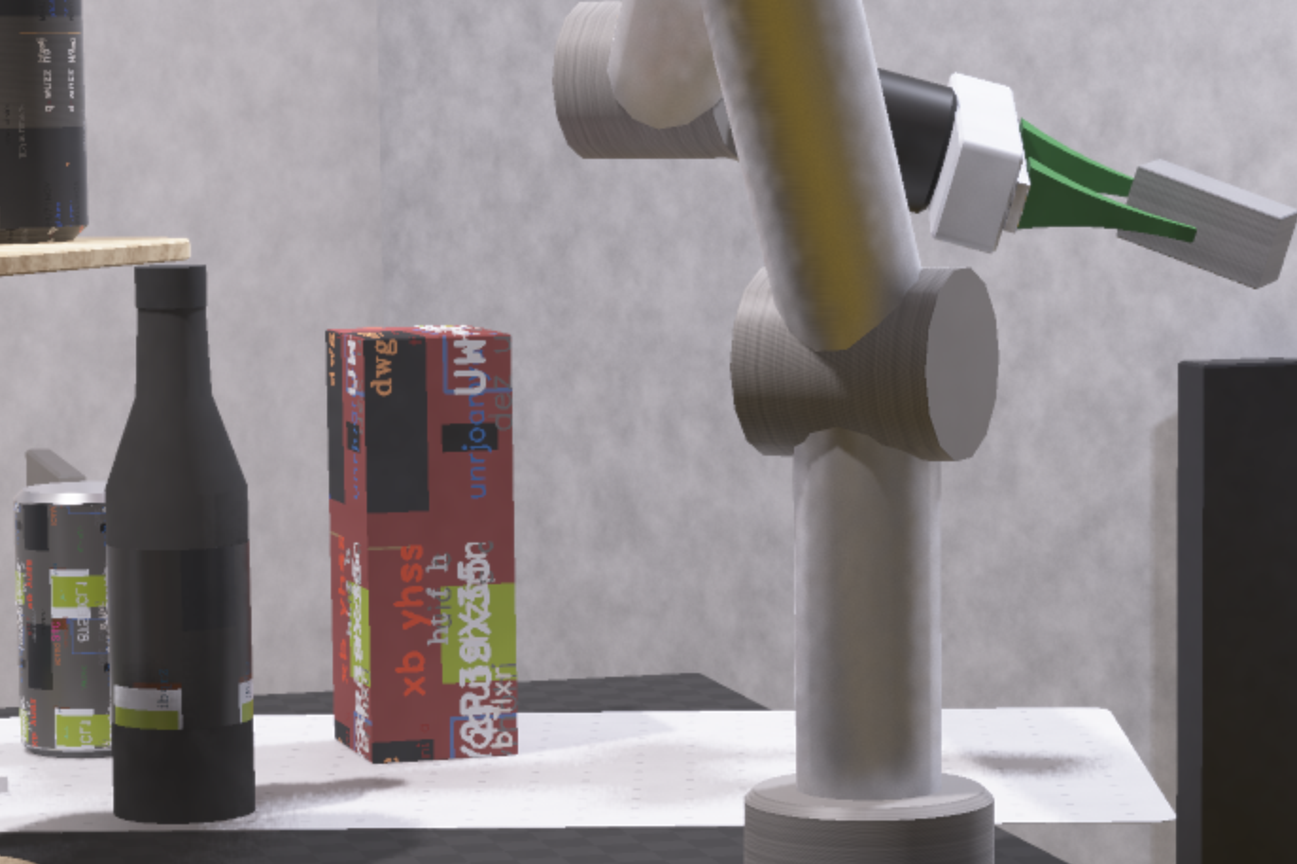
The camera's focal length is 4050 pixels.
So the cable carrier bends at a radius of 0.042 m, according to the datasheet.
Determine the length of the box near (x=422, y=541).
0.2 m
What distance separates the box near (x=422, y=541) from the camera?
1.83 m
